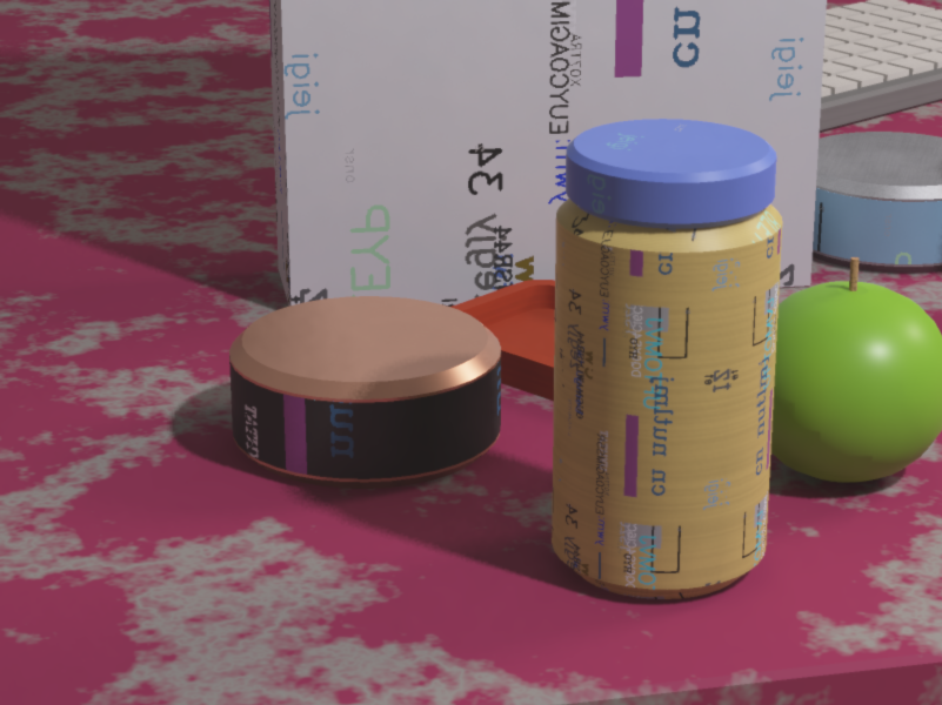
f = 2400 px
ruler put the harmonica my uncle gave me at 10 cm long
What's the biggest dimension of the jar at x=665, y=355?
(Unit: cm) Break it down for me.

Distance from the camera ≈ 66.0 cm
Endpoints: (664, 598), (670, 119)
Size in the image = √((670 − 664)² + (598 − 119)²) = 479 px
Real size = distance from the camera × size in the image / focal length = 66.0 × 479 / 2400 = 13.2 cm
